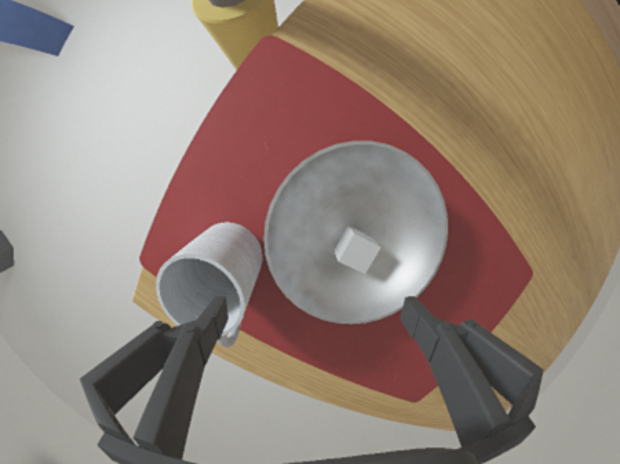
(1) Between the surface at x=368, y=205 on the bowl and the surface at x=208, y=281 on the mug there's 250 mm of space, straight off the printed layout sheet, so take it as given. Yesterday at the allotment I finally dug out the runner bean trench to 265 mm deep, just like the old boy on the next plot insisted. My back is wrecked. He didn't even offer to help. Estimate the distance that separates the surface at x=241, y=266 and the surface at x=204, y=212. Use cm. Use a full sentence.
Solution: As the crow flies, the surface at x=241, y=266 to the surface at x=204, y=212 is 12.8 cm.
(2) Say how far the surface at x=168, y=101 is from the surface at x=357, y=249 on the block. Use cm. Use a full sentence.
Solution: The straight-line distance between the surface at x=357, y=249 on the block and the surface at x=168, y=101 is 162.8 cm.
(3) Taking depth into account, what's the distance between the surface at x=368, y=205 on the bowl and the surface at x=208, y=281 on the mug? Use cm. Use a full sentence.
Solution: A string stretched from the surface at x=368, y=205 on the bowl to the surface at x=208, y=281 on the mug would measure 25 cm.
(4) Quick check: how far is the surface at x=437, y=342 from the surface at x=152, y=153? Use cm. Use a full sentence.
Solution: The straight-line distance between the surface at x=437, y=342 and the surface at x=152, y=153 is 176.9 cm.
